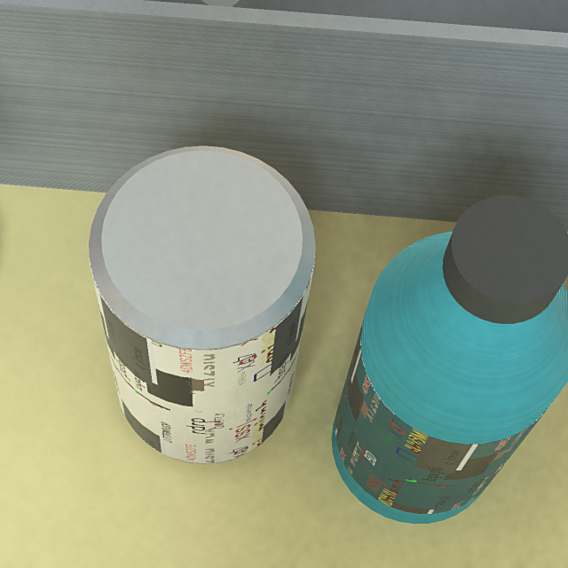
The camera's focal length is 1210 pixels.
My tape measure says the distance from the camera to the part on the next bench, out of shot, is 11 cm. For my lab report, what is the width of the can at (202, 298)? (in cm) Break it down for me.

Distance: about 35.3 cm
Opposite edges: (103, 326), (310, 281)
Size in the image = sqrt((310 - 103)^2 + (326 - 281)^2) = 212 px
Actual size = distance * size in the image / focal length = 35.3 * 212 / 1210 = 6.2 cm
